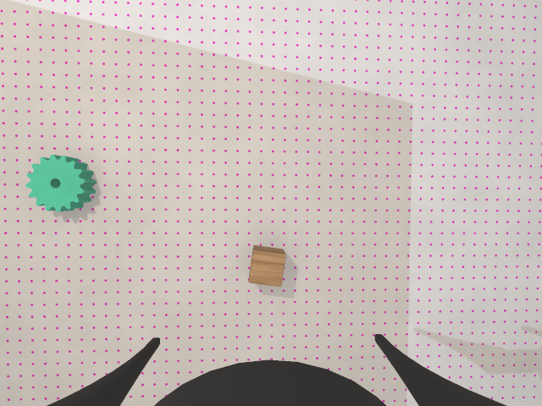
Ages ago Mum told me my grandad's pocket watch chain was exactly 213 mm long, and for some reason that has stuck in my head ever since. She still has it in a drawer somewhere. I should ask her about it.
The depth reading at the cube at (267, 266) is 300 mm.
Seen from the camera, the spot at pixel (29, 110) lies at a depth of 315 mm.
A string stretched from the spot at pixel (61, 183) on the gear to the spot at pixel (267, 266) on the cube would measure 210 mm.
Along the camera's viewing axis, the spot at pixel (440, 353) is 345 mm out.
